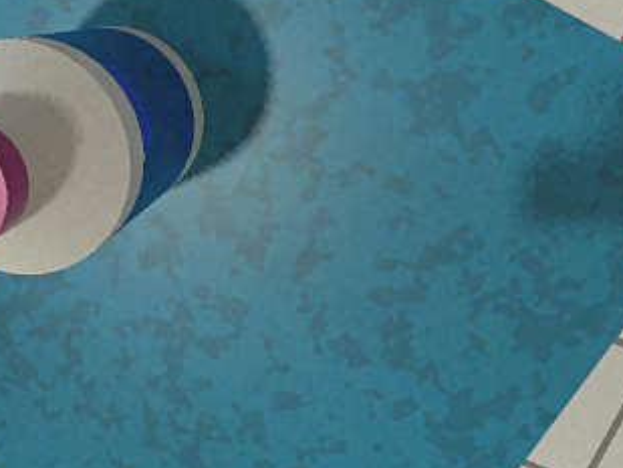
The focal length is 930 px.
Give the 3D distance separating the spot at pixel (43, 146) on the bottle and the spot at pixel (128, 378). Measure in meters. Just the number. 0.158
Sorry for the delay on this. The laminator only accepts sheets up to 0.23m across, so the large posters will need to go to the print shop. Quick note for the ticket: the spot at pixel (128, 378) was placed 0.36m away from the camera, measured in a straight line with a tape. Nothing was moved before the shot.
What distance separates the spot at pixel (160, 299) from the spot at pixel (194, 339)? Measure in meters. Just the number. 0.02
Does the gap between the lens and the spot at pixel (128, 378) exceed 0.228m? Yes.
